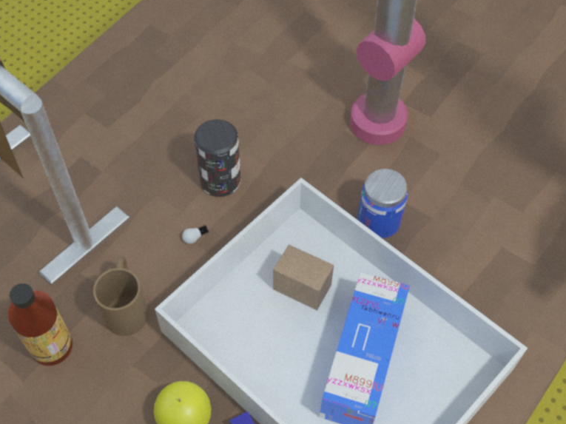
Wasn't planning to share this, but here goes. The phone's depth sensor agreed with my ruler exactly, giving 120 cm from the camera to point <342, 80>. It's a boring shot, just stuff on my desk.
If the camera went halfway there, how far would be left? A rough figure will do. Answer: 60 cm
